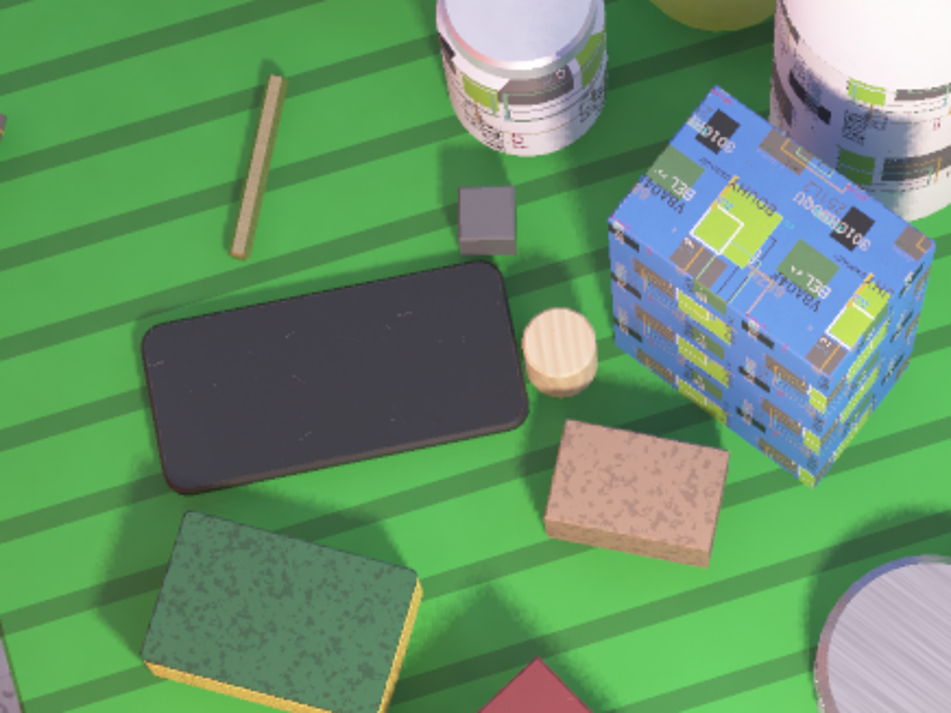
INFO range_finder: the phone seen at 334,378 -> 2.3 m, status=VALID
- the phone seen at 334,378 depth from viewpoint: 2.3 m.
